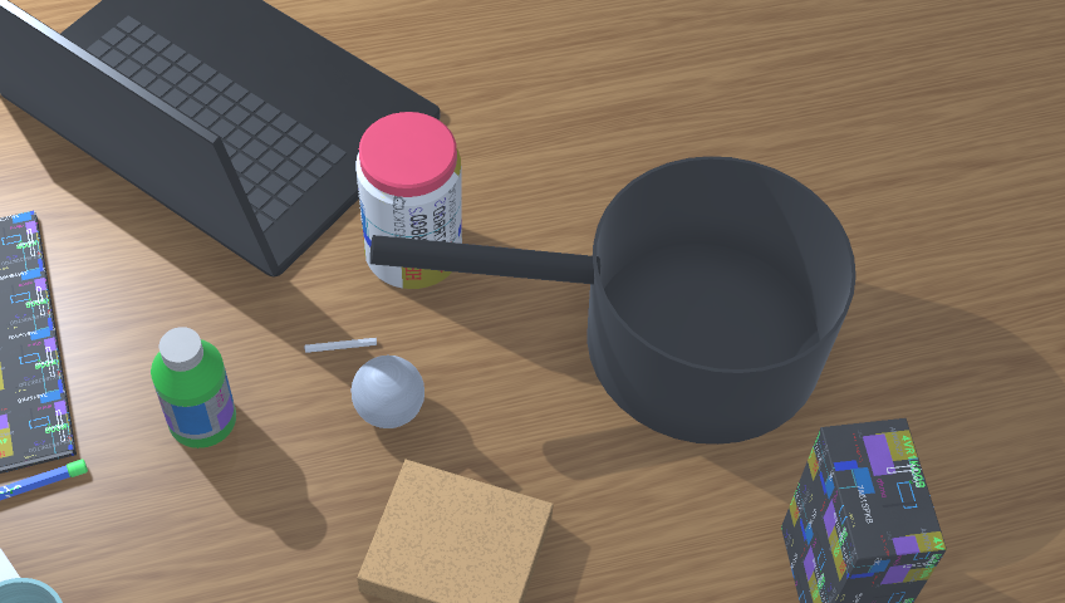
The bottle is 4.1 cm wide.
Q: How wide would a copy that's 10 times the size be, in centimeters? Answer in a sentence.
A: That would be 41 cm.
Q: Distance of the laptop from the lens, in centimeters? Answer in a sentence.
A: It's 111.3 cm away.
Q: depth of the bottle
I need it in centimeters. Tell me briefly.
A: Depth: 90.8 cm.
